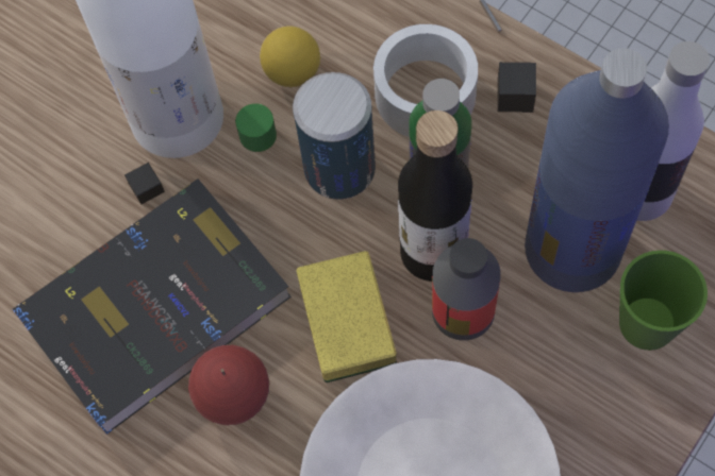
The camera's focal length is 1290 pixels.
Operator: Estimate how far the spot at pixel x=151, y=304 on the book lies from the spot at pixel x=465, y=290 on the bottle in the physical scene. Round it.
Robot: 28cm.
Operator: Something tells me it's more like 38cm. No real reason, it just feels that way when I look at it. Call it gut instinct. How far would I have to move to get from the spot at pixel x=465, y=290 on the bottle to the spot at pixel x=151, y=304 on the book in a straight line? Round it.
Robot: 28cm.
